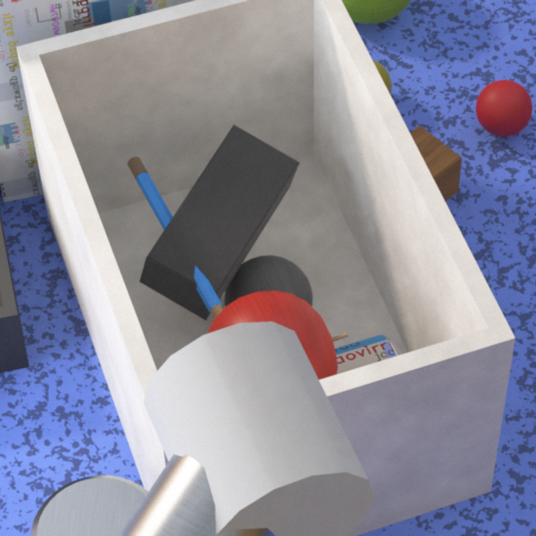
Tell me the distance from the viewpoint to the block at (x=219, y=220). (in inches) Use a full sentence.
The camera depth at the block at (x=219, y=220) is 45.5 inches.

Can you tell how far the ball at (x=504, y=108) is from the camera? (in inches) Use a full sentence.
Measured from the camera, the ball at (x=504, y=108) is 50.7 inches away.

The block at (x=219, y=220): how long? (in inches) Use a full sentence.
The longest visible dimension of the block at (x=219, y=220) is 4.6 inches.

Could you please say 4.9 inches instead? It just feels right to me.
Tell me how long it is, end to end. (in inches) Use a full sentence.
Along its longest axis, the block at (x=219, y=220) measures 4.6 inches.

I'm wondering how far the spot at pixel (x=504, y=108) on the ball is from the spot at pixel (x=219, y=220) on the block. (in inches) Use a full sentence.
The spot at pixel (x=219, y=220) on the block and the spot at pixel (x=504, y=108) on the ball are 9.6 inches apart.

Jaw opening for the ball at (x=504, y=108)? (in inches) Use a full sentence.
In reality, the ball at (x=504, y=108) is 1.5 inches wide.

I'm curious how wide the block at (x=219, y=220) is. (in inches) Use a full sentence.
For the block at (x=219, y=220), the width is 2 inches.

